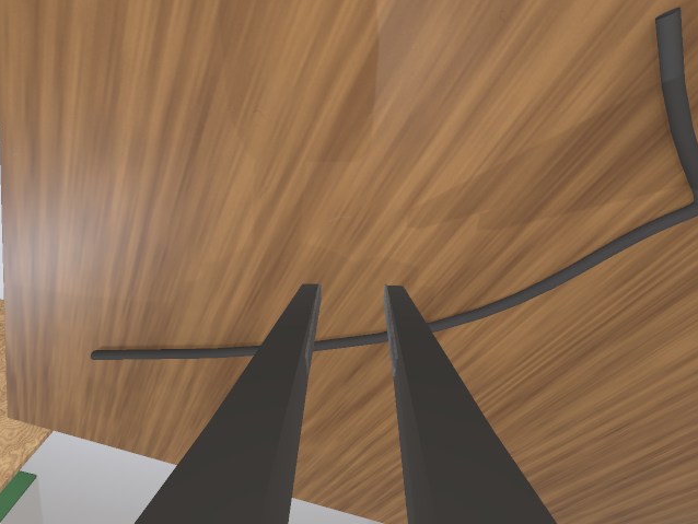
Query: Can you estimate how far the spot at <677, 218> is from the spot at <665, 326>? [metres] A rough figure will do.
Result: 0.07
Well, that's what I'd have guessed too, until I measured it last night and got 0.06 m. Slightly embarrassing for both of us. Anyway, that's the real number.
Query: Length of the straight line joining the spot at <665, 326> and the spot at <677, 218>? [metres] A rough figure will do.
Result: 0.06
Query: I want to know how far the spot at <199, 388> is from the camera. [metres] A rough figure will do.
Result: 0.17
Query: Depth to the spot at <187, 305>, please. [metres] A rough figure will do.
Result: 0.14
